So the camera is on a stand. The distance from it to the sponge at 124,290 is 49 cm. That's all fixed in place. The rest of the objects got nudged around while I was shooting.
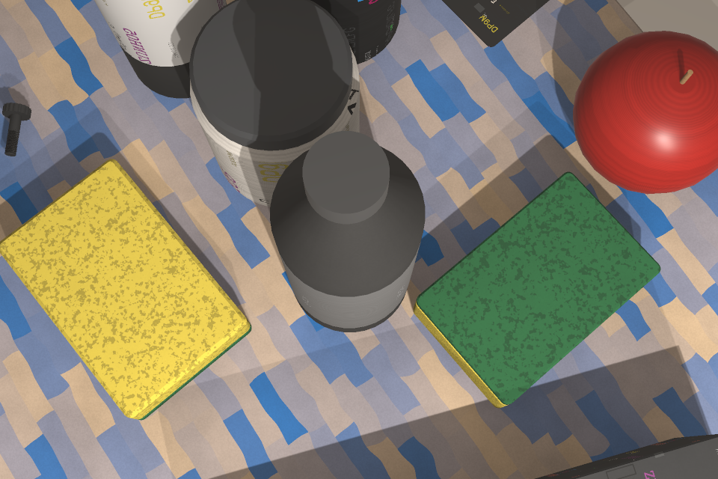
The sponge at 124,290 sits 49 cm from the camera.
